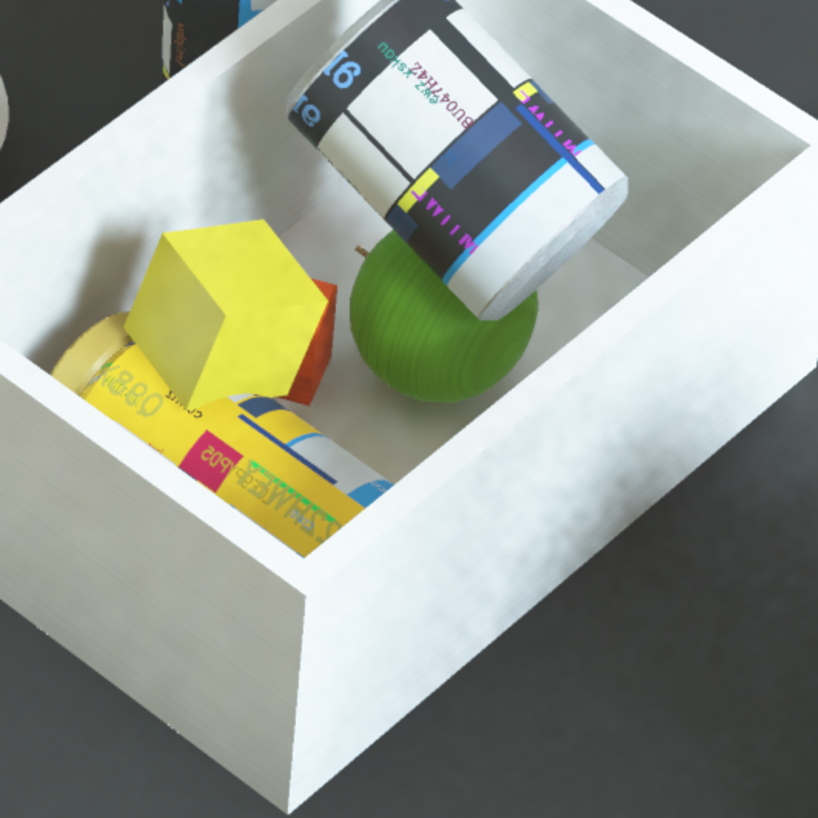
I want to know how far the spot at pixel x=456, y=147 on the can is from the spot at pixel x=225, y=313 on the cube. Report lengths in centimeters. The 3D distance between the spot at pixel x=456, y=147 on the can and the spot at pixel x=225, y=313 on the cube comes to 10 cm.
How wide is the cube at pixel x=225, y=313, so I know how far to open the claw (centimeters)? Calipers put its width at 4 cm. The span of the cube at pixel x=225, y=313 from edge to edge is 4 cm.
